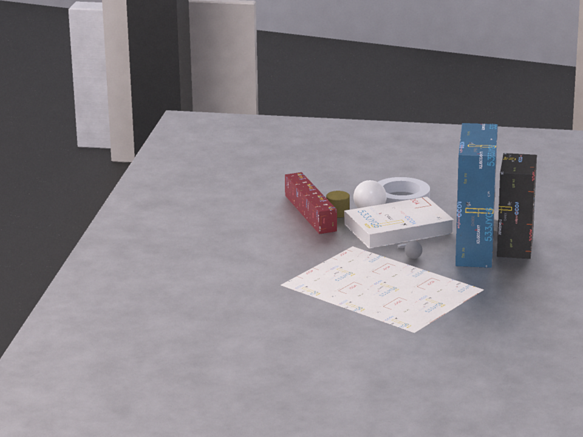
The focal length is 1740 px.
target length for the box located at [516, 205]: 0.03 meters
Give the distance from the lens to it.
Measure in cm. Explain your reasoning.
True size ≈ 19.2 cm
Edge pixels: (514, 257), (519, 153)
Size in the image = √((519 − 514)² + (257 − 153)²) = 104 px
Distance from the camera = focal length × true size ÷ size in the image = 1740 × 19.2 ÷ 104 = 321.2 cm
